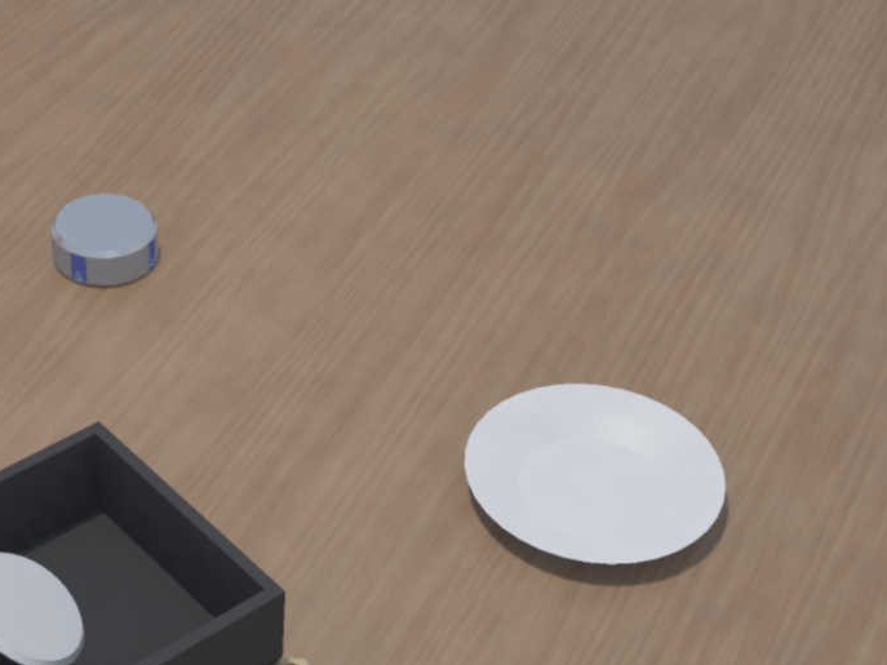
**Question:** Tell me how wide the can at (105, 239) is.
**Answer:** Close to 0.08 metres.

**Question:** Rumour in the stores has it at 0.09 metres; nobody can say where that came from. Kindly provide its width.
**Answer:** The can at (105, 239): about 0.08 metres.

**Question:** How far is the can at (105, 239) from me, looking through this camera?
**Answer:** I'd say 1.5 metres.

